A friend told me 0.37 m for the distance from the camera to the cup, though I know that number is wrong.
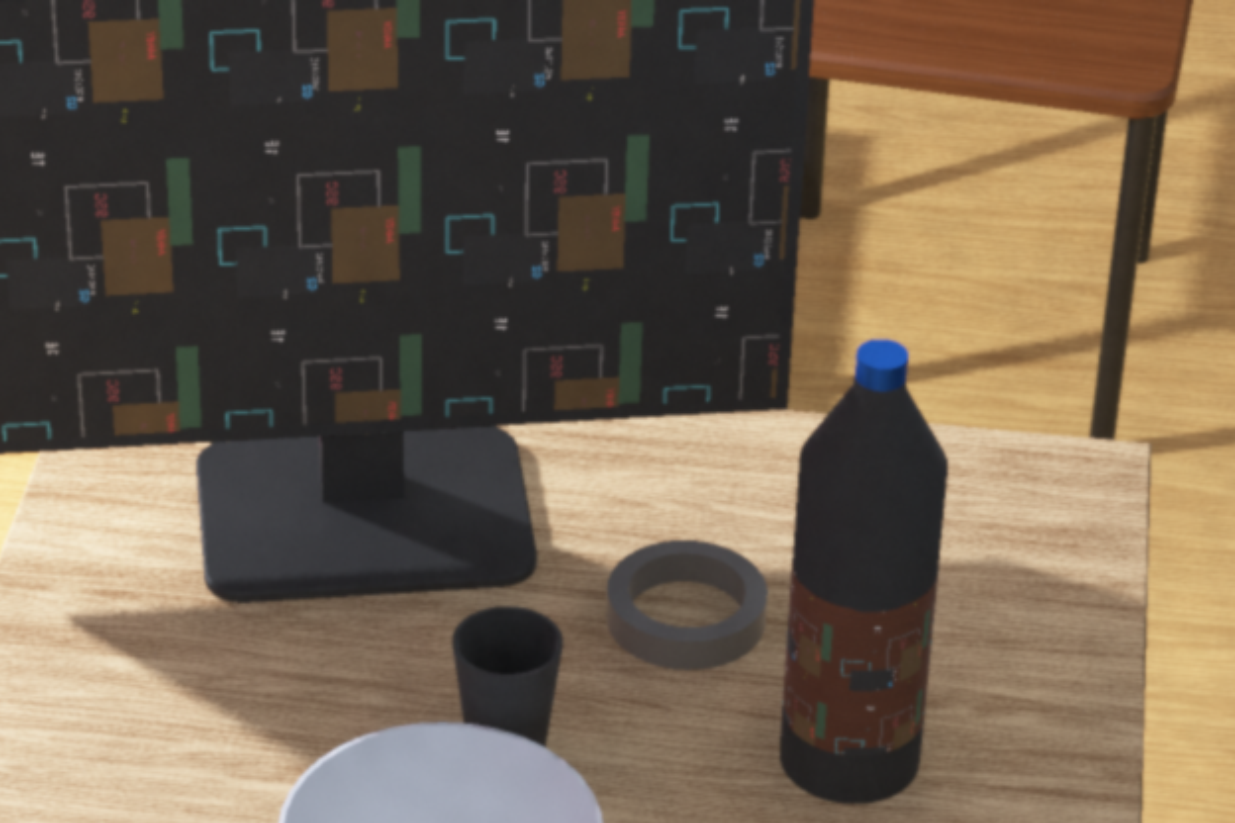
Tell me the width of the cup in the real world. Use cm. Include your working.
Distance: about 242.5 cm
Endpoints: (455, 663), (555, 680)
Size in pixels = sqrt((555 - 455)^2 + (680 - 663)^2) = 101 px
Focal length: about 4000 px
Real size = distance * size in pixels / focal length = 242.5 * 101 / 4000 = 6.1 cm
